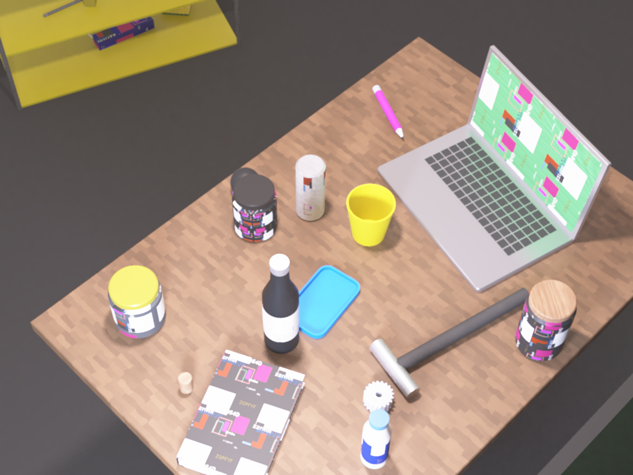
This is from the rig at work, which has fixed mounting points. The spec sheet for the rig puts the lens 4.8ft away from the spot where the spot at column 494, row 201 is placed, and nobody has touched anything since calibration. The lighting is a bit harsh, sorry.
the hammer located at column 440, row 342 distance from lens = 4.3ft
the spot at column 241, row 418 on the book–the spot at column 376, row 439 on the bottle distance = 0.6ft
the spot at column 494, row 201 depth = 4.8ft
